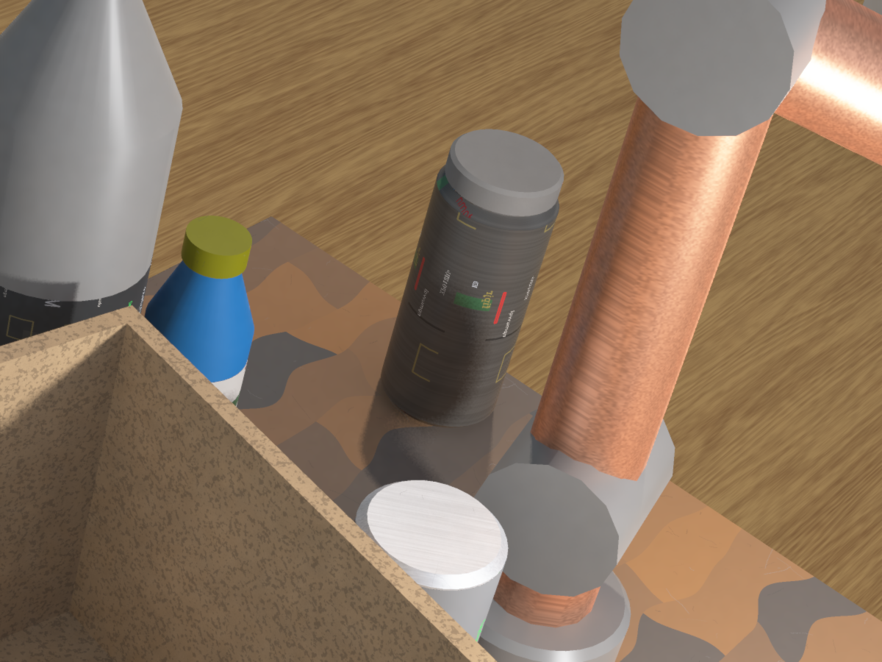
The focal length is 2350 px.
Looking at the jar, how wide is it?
The width across the jar works out to 6.3 cm.
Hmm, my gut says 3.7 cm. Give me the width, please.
For the jar, the width is 6.3 cm.
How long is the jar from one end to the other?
The true length of the jar, not its pixel size, is 16.1 cm.
